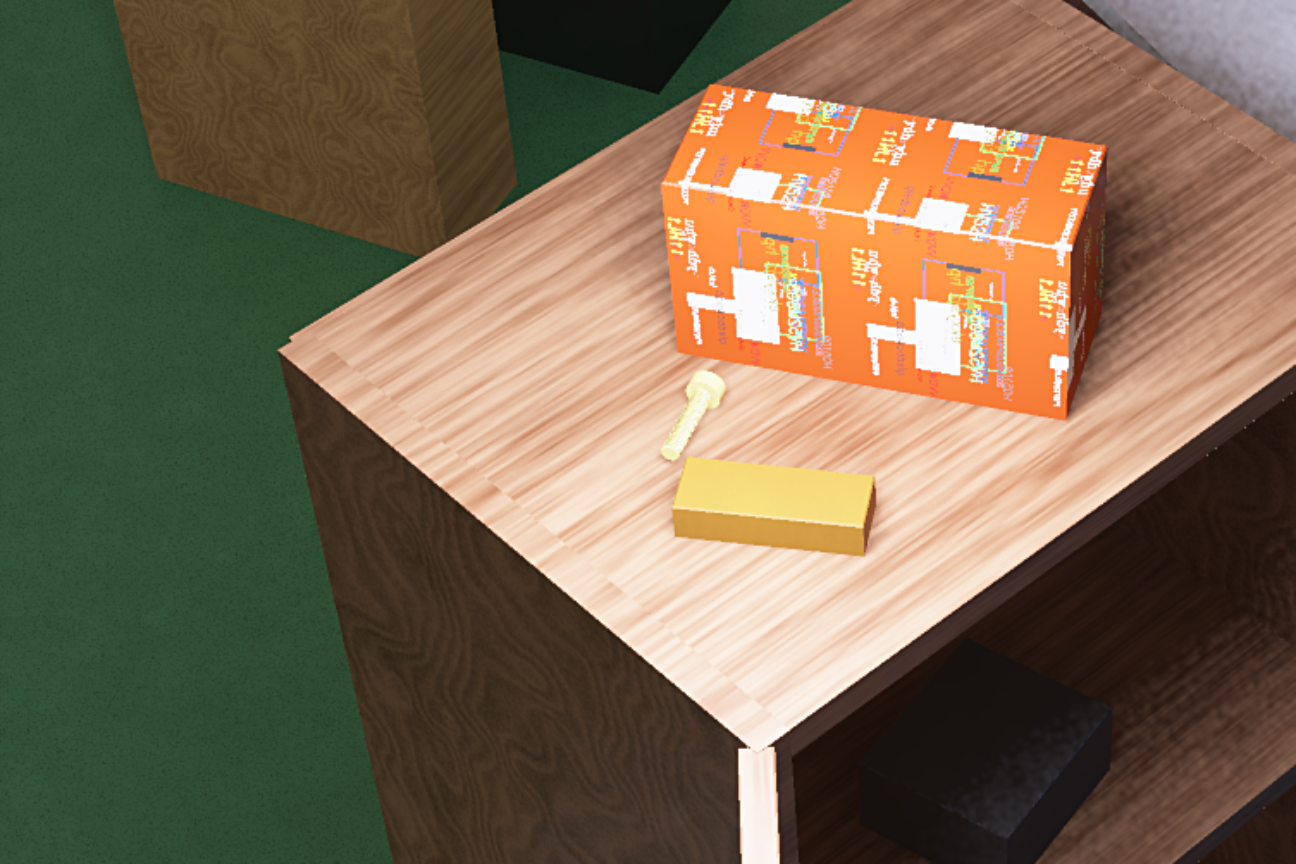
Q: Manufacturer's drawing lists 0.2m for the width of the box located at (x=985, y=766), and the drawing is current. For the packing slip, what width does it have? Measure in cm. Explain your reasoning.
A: True span = 20.0 cm (from the question)
So the width is 20.0 cm.
